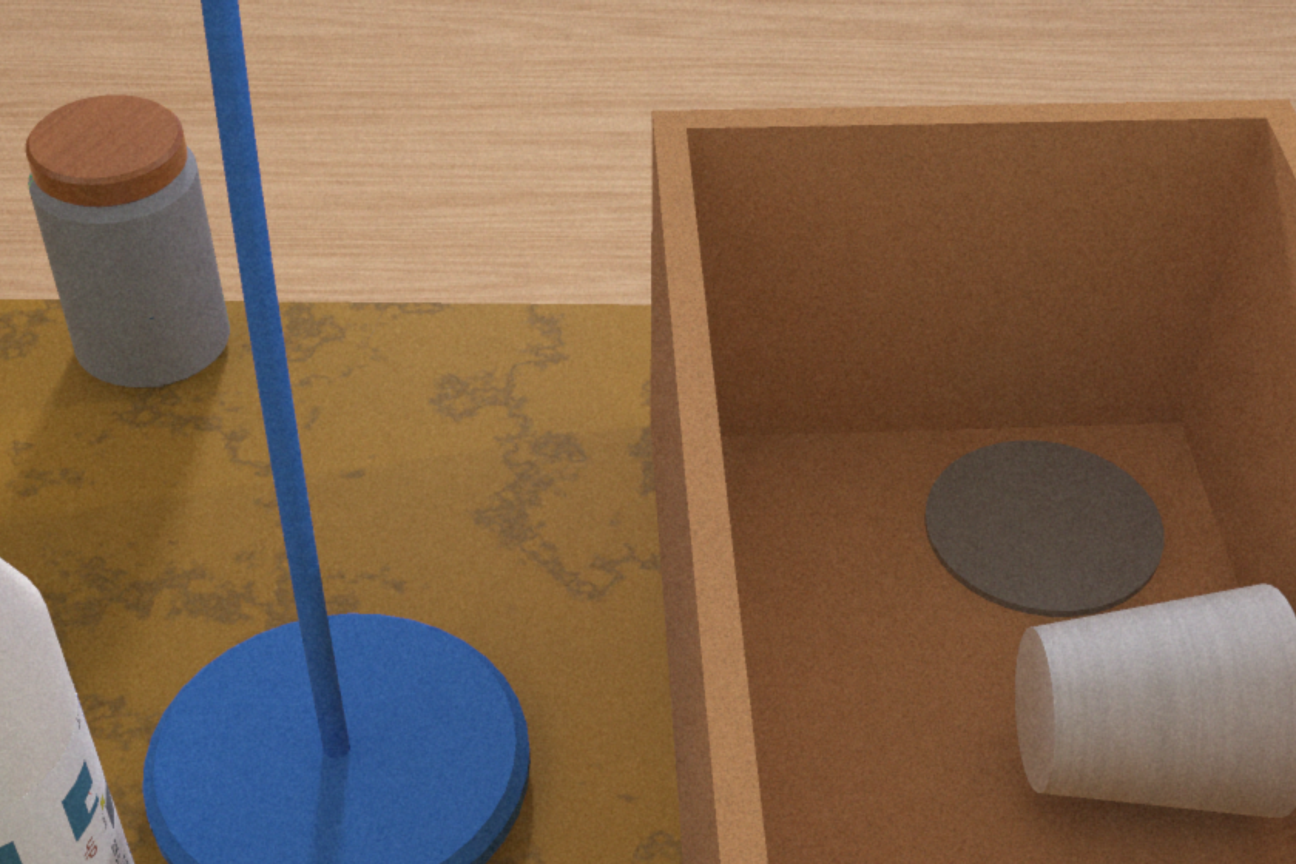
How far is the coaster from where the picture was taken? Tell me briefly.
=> Somewhere near 832 millimetres.
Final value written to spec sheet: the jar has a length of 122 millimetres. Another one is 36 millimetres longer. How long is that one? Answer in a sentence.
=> That would be 158 millimetres.
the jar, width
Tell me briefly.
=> 65 millimetres wide.
